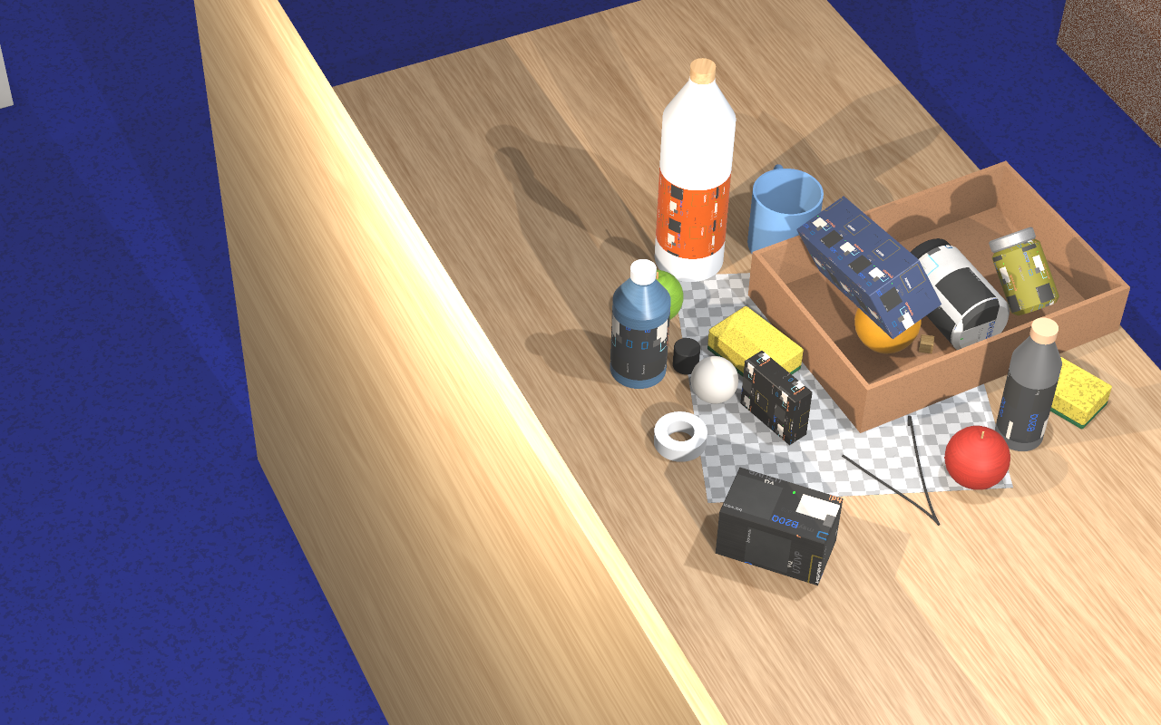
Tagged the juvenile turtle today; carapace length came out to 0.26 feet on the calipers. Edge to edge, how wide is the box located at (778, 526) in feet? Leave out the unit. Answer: 0.4
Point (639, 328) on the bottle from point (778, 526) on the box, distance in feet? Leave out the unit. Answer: 1
